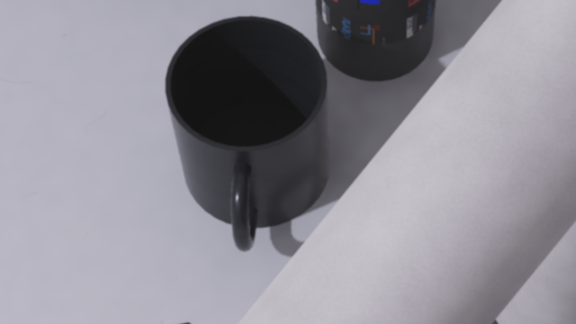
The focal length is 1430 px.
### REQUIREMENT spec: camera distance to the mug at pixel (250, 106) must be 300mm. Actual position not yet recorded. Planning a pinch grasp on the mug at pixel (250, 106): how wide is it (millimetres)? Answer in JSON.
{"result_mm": 88}

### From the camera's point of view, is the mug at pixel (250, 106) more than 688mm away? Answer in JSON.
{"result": true}

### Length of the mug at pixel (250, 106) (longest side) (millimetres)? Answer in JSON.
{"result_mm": 125}

